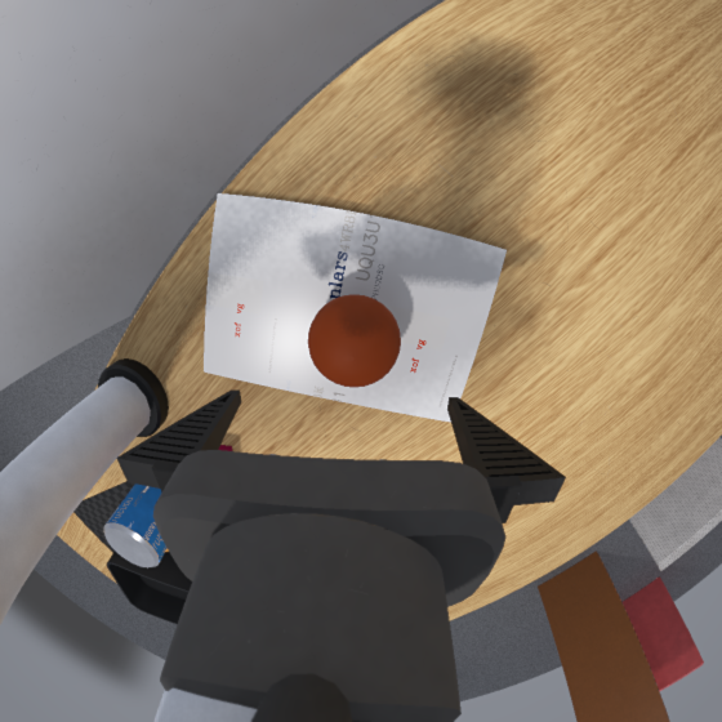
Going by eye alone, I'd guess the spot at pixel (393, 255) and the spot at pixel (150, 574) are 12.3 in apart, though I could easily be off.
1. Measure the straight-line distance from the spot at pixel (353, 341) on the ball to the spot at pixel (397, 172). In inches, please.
Somewhere around 5.7 in.
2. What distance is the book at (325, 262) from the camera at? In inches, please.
Depth: 10.5 in.
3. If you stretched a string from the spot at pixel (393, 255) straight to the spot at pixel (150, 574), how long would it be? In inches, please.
Straight line: 21.8 in.
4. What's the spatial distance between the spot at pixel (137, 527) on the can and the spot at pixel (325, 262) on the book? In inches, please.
Roughly 12.8 in.
